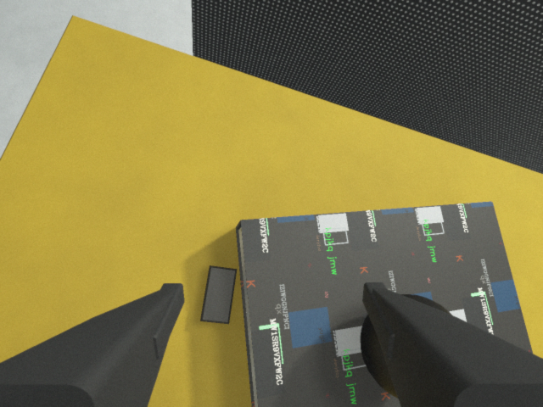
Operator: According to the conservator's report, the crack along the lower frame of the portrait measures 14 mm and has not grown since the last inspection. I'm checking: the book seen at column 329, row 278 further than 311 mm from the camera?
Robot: No
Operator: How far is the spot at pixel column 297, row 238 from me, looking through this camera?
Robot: 211 mm
